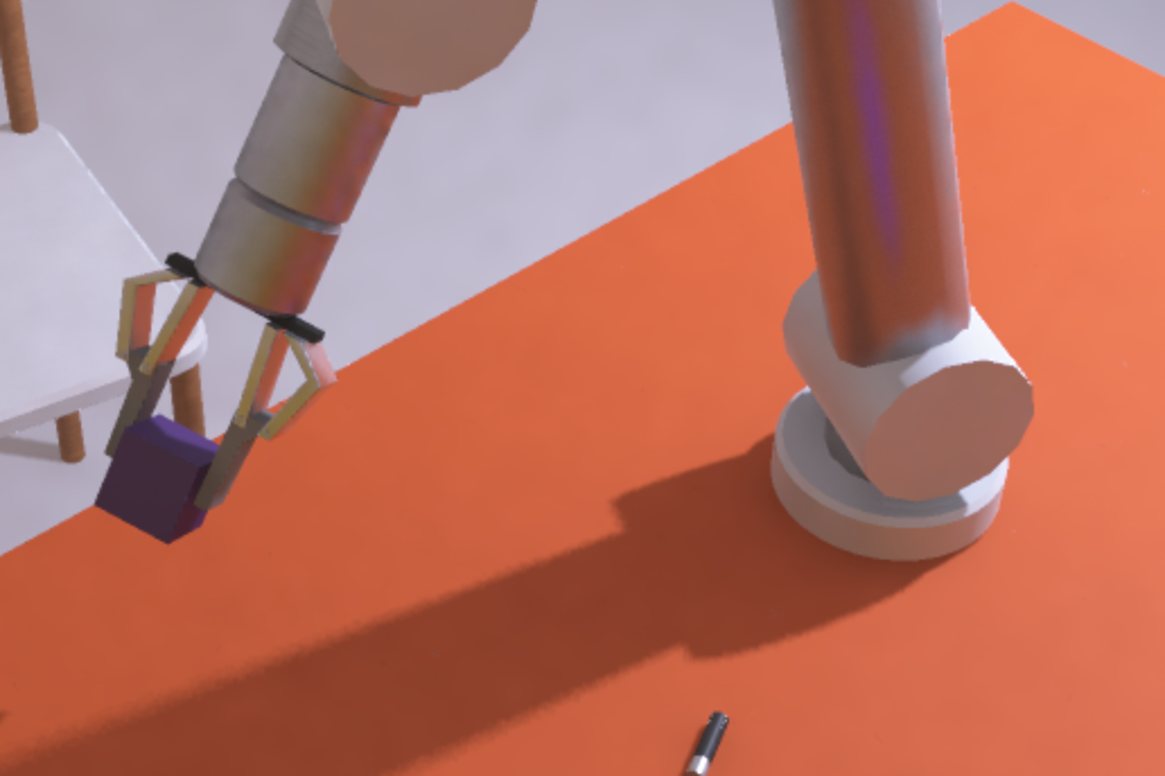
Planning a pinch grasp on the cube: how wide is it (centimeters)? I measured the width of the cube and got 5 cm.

5 centimetres

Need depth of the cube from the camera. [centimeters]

approx. 117.1 centimetres

